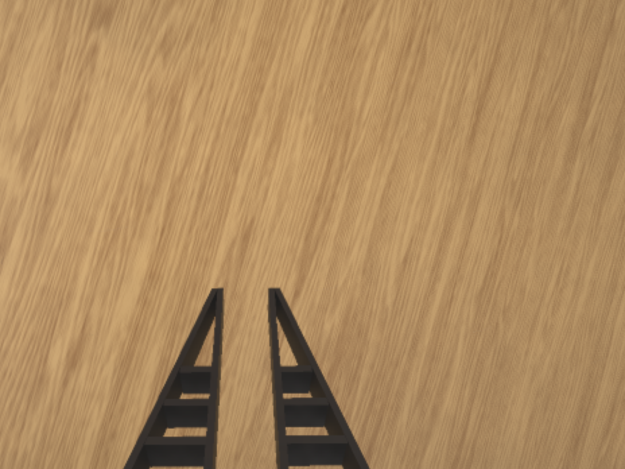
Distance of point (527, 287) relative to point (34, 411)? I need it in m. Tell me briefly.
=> It comes to 0.395 metres.
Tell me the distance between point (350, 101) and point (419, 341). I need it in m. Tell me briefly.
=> They're about 0.195 metres apart.
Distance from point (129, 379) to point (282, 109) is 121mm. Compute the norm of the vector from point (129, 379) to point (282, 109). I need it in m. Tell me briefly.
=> 0.121 metres
